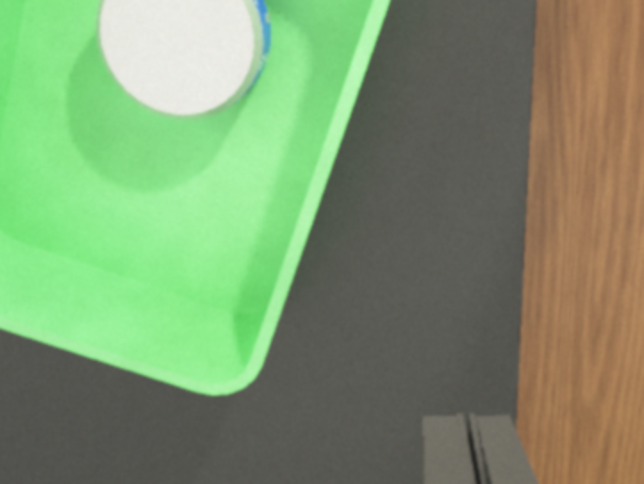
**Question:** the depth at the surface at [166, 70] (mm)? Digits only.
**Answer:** 366

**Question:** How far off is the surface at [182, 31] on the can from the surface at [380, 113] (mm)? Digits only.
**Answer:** 115

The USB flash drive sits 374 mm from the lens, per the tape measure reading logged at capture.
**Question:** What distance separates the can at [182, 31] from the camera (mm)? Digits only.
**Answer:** 358

